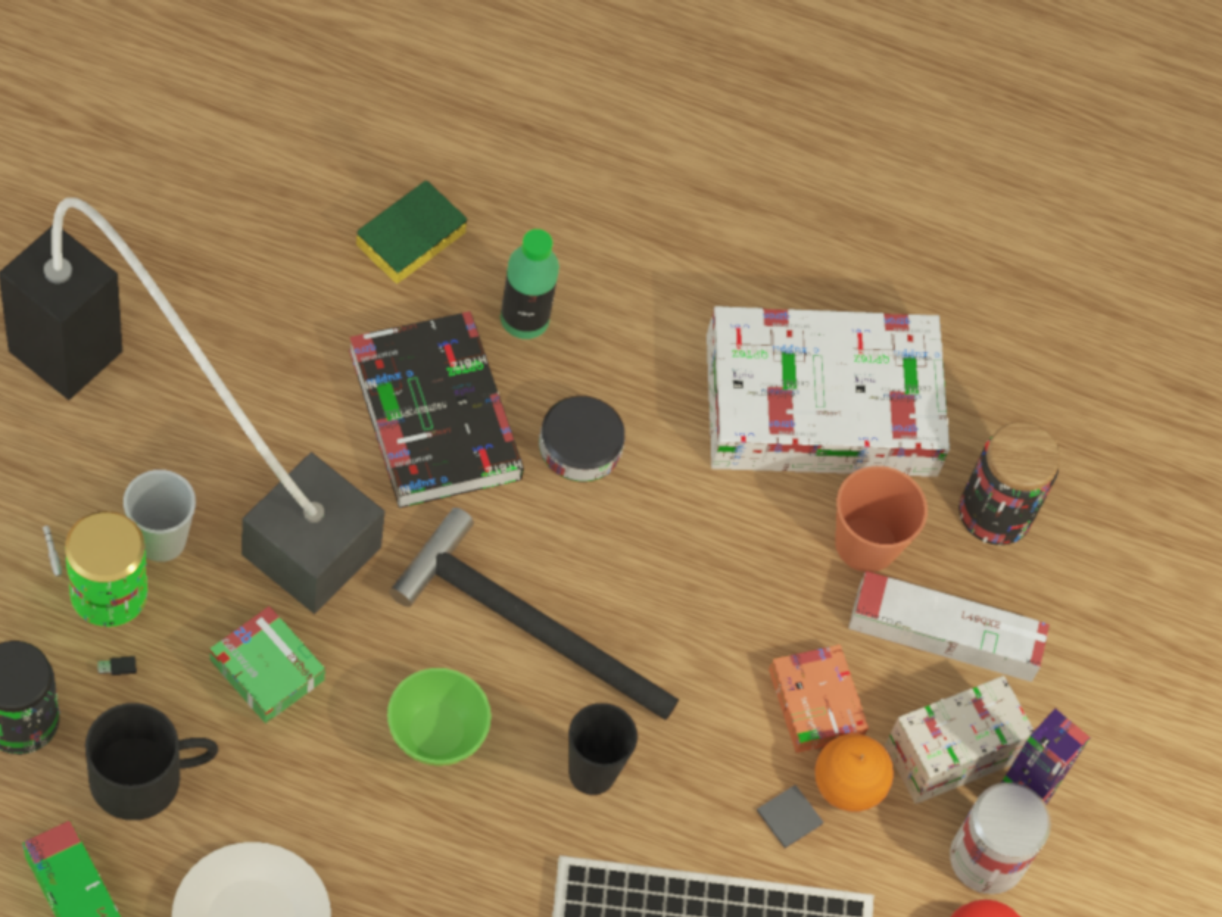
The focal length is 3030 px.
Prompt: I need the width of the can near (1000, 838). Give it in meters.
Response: 0.07

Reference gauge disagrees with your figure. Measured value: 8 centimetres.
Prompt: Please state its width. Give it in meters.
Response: 0.08

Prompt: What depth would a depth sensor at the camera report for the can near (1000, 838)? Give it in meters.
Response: 3.14

